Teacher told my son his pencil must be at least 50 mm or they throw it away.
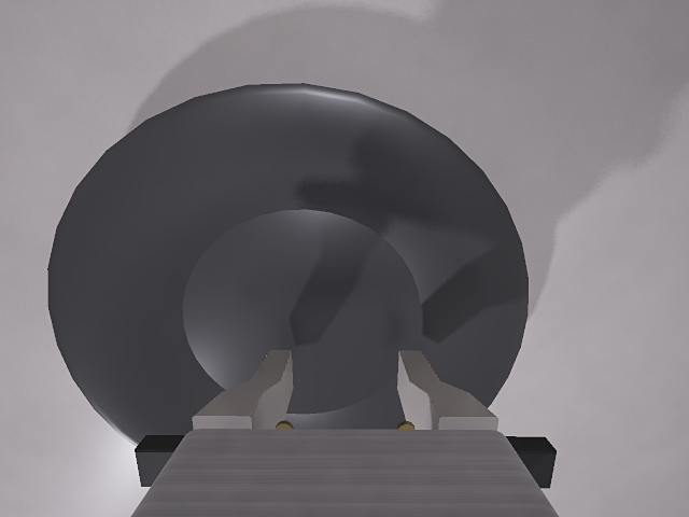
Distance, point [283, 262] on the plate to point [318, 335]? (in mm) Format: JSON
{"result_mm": 40}
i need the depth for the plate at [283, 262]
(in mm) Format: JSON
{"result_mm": 124}
